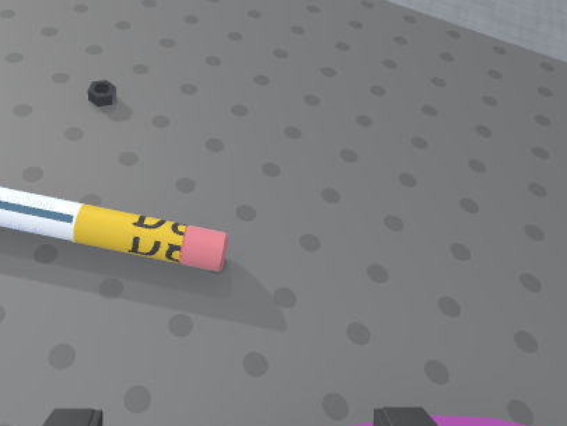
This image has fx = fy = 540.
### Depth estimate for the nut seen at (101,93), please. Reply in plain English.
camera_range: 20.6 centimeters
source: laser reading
20.6 centimeters, as you mentioned.

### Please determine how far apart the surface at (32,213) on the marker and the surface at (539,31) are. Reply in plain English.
It comes to 28.4 centimeters.

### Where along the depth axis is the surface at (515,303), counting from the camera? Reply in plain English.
The camera is 18.8 centimeters from the surface at (515,303).

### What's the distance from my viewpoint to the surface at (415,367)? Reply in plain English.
That's 16.5 centimeters.

